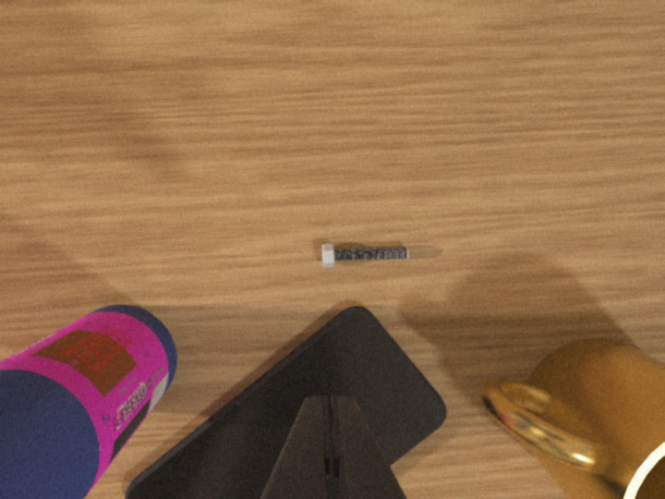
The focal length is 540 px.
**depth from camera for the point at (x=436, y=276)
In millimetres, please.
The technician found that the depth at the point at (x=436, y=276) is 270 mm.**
270 mm

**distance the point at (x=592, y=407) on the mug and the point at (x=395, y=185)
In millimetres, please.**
Approx. 129 mm

